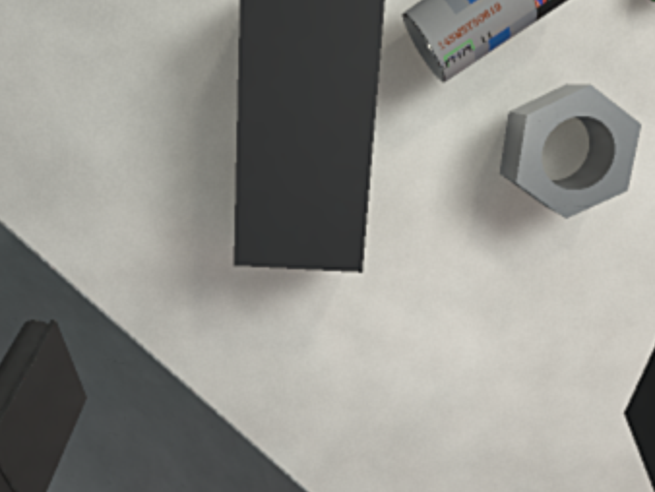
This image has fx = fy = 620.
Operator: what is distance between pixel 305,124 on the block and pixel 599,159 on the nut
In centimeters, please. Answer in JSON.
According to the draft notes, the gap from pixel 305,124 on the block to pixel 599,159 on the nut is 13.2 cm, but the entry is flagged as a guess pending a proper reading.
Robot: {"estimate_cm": 10.5}
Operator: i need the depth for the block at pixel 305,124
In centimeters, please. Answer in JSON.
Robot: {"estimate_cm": 19}
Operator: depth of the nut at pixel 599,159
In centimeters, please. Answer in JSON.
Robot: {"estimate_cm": 21.6}
